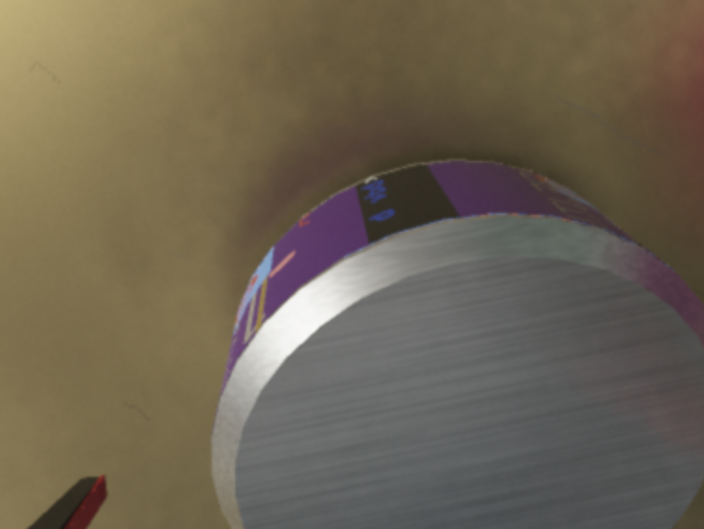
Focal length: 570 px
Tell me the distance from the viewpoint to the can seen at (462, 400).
0.08m

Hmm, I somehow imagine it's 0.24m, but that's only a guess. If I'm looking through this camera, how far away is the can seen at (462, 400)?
0.08m

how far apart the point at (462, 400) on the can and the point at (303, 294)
0.03m

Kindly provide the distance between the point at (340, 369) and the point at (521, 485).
0.04m

